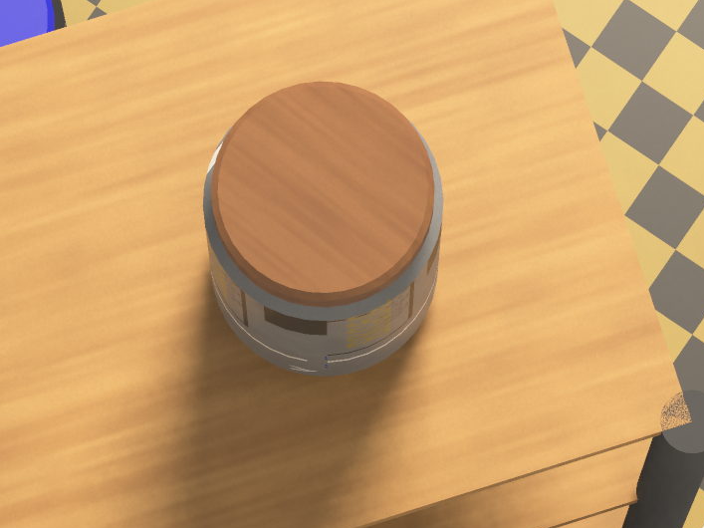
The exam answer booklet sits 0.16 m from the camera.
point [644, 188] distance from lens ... 2.14 m.
